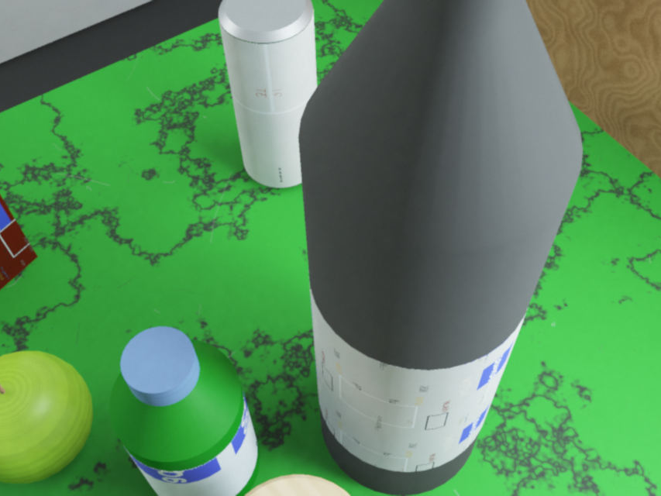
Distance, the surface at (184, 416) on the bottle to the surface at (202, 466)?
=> 3 cm
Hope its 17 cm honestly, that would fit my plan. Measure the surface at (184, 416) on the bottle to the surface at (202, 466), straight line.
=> 3 cm
